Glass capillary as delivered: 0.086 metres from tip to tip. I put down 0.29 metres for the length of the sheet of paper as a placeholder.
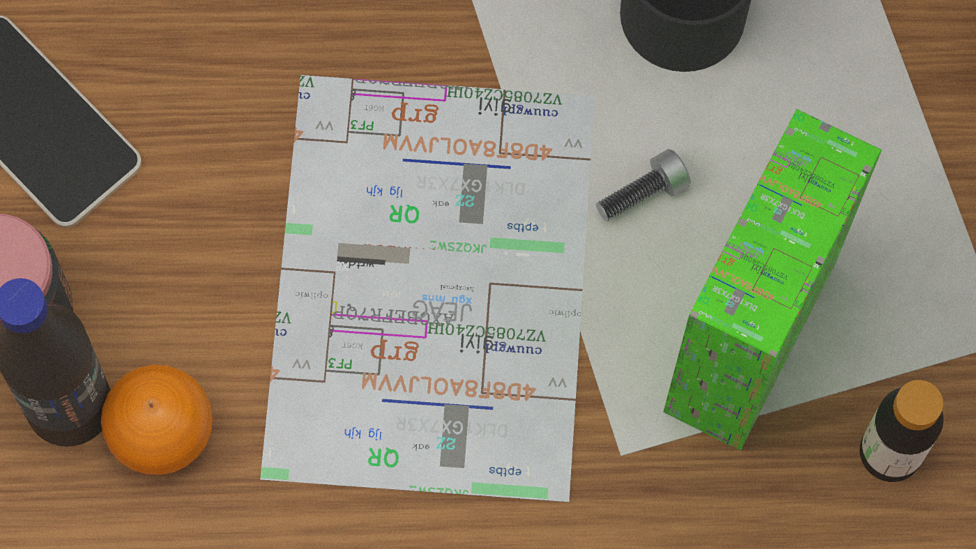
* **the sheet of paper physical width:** 0.21 metres
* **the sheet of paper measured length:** 0.3 metres
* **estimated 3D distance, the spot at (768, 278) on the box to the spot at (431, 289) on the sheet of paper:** 0.31 metres
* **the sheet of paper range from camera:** 1.94 metres
